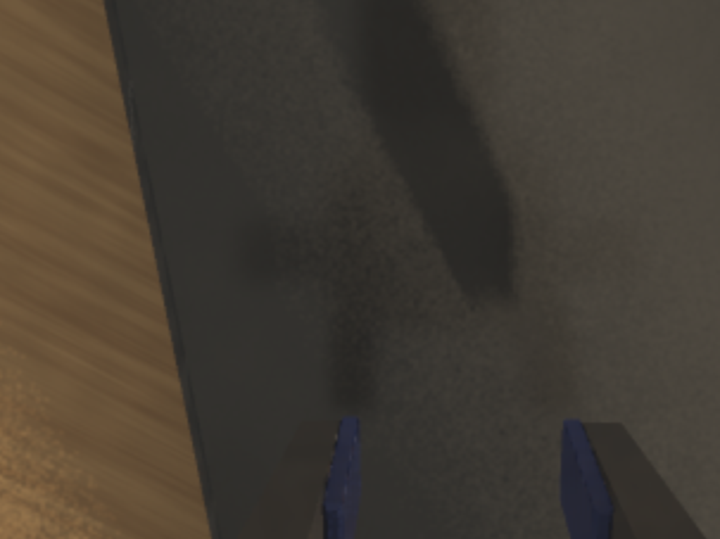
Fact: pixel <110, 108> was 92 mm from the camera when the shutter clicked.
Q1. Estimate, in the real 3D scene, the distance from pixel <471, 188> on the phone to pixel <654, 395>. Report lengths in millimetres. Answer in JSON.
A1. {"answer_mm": 31}

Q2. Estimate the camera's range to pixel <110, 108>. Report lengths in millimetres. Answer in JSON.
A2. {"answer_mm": 92}

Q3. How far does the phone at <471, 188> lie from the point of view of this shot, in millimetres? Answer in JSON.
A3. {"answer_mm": 84}

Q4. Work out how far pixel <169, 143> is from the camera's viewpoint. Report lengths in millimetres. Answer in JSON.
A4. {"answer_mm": 85}

